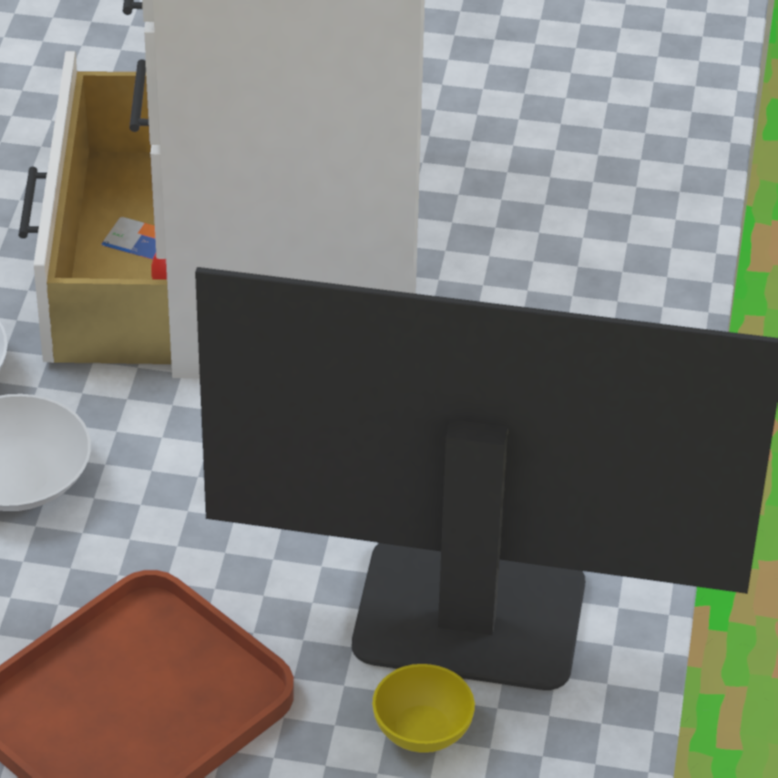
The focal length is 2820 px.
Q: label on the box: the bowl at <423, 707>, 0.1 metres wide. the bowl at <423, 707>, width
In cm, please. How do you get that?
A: Actual size = 10.0 cm (given)
So the width is 10.0 cm.
